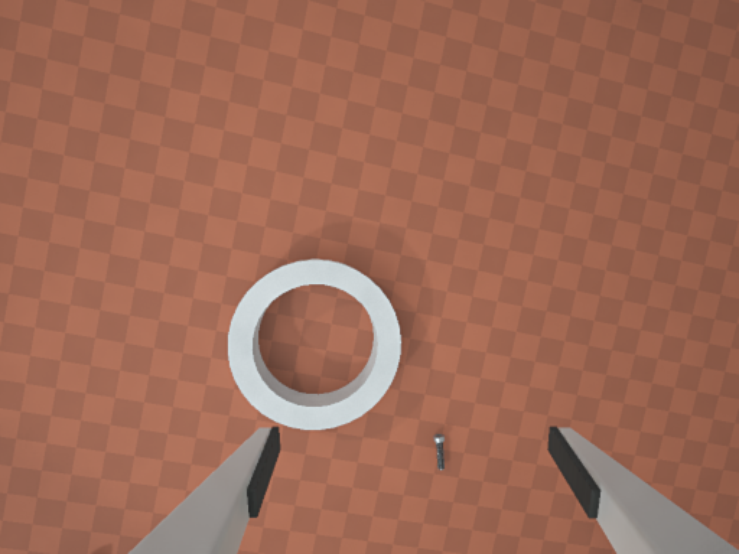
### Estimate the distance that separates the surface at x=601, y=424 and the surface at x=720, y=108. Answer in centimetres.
23.7 cm.

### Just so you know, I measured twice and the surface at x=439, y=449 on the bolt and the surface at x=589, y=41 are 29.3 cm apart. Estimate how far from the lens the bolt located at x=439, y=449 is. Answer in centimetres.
30.4 cm.

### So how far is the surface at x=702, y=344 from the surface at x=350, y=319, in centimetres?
25.6 cm.

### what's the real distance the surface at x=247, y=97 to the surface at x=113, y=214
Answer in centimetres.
11.1 cm.

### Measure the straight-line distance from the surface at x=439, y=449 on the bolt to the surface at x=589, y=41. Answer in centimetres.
29.3 cm.

